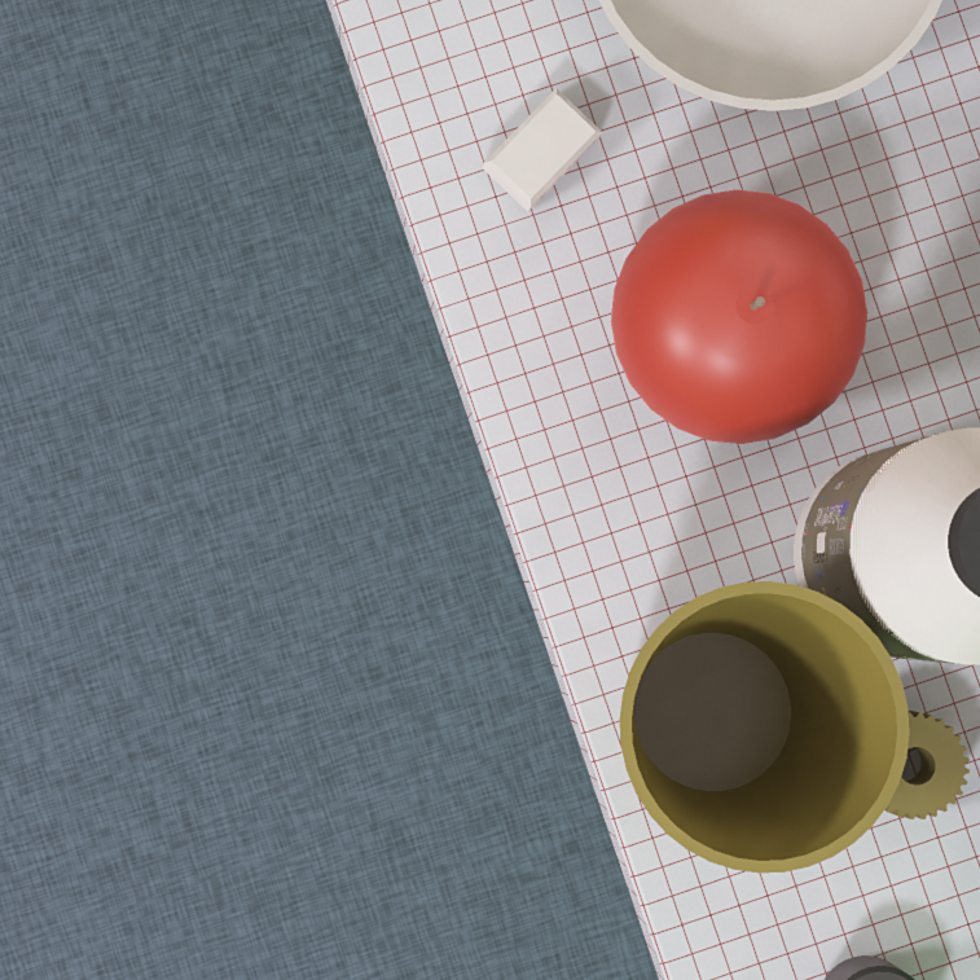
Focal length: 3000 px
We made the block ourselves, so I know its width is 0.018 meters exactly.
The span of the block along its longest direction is 0.03 meters.
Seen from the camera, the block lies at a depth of 0.834 meters.
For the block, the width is 0.018 meters.
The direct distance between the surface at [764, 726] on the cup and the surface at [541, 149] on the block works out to 0.171 meters.
